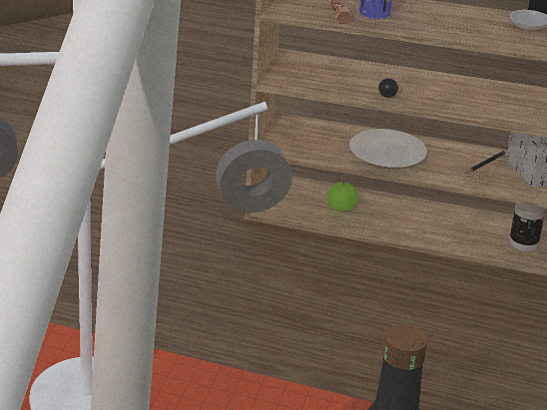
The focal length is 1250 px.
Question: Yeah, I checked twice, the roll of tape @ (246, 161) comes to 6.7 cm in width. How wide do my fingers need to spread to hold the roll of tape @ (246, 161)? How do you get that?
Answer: Actual size: about 6.7 cm (your figure)
No estimate is needed, so the answer is 6.7 cm.
